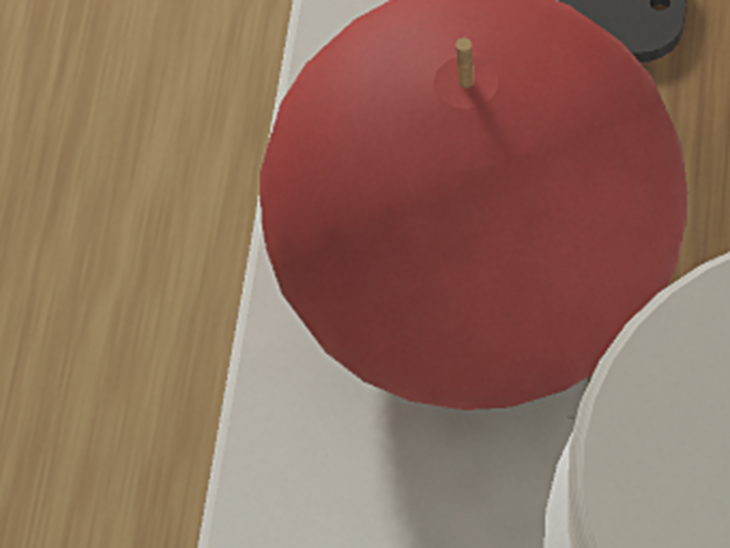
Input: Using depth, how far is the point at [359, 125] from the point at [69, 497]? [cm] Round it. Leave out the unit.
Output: 79
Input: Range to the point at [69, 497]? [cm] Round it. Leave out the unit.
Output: 128
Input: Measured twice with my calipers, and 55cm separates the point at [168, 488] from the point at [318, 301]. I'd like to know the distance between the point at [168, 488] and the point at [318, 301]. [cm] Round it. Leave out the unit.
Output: 55
